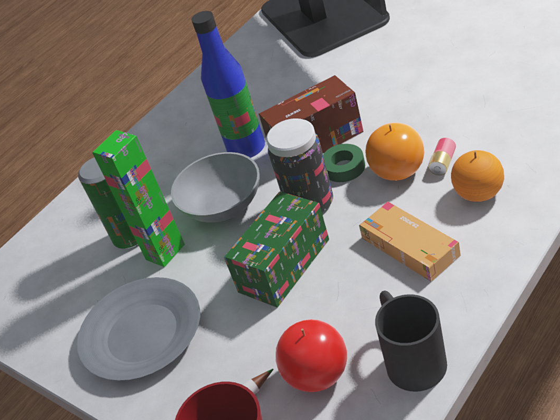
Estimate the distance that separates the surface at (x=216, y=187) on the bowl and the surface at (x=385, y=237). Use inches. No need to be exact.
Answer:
12 in
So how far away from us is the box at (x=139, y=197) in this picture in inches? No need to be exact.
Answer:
43 in
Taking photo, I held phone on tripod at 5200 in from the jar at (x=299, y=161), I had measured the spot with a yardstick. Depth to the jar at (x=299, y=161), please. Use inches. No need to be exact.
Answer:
5200 in can't be right. It looks like about 43 in.
